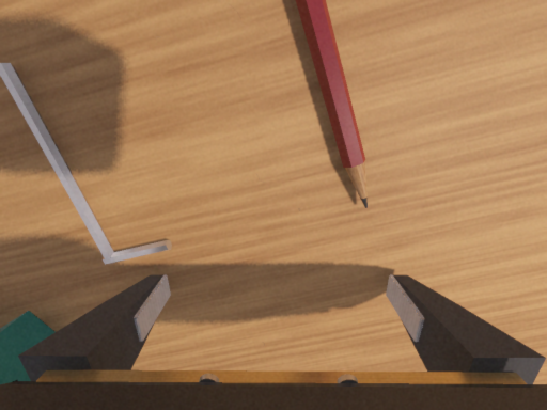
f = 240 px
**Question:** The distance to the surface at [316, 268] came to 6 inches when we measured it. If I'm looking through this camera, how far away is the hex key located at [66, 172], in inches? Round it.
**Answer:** 5 inches

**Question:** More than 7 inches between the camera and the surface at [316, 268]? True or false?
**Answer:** false

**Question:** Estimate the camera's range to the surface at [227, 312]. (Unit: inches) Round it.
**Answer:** 6 inches

